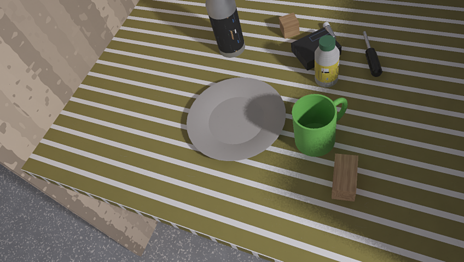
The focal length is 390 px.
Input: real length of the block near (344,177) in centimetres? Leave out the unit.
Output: 7.7
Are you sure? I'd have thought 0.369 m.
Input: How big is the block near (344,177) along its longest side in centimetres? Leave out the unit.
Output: 7.7
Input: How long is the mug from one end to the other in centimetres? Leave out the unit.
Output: 11.4
